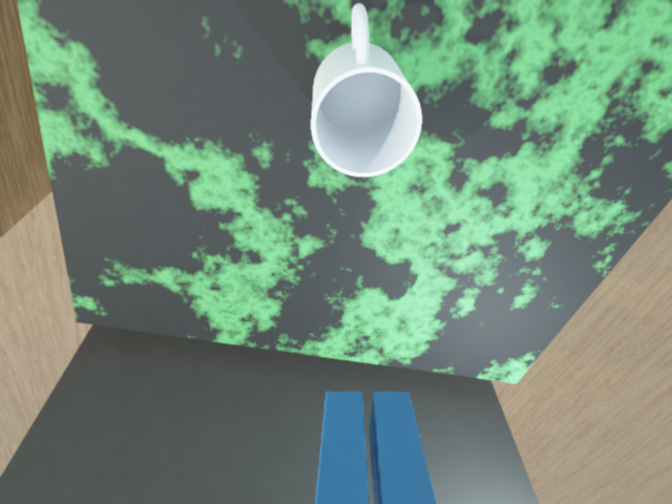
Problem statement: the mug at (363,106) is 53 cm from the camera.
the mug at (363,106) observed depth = 53 cm
